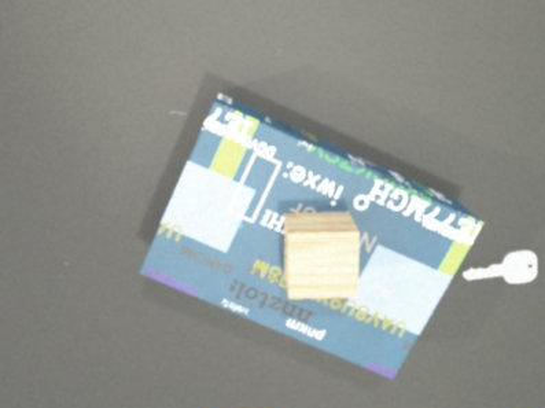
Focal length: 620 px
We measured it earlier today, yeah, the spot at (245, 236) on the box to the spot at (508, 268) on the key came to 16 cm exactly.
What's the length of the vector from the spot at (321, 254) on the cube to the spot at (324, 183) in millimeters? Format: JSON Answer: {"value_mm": 41}
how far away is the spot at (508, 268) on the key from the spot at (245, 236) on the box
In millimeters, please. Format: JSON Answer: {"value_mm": 160}
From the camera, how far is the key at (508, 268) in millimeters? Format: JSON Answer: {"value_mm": 366}
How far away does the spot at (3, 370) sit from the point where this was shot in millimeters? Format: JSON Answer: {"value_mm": 376}
